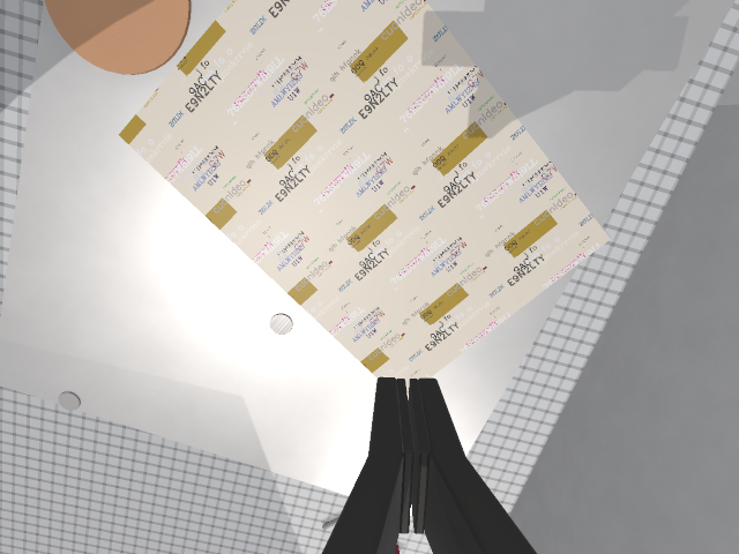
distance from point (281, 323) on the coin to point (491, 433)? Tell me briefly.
The direct distance between point (281, 323) on the coin and point (491, 433) works out to 20.8cm.
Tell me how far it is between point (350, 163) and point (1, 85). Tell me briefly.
Straight-line distance, point (350, 163) to point (1, 85): 24.1cm.
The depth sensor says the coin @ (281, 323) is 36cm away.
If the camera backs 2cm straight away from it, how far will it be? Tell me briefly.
That comes to 38cm.
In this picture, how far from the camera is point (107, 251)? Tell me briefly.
Relative to the camera, point (107, 251) sits at a depth of 34.3cm.
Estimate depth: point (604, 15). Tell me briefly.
The range from the camera to point (604, 15) is 28.8cm.
